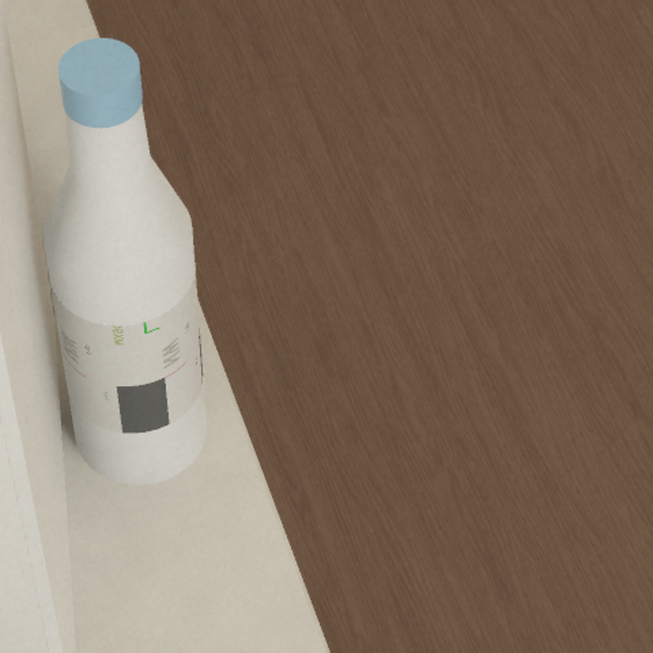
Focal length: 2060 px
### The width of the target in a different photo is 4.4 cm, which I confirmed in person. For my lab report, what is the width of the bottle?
Looks like 5.8 cm.

